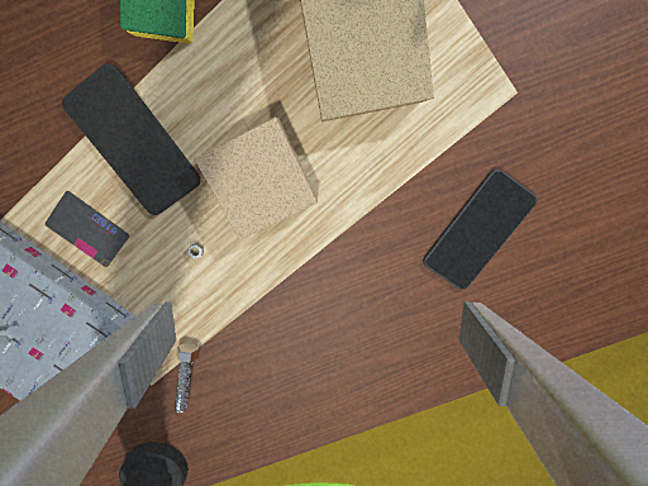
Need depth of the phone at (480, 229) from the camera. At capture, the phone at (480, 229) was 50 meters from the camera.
Roughly 0.461 meters. The 50 meters figure must have the wrong number or unit.
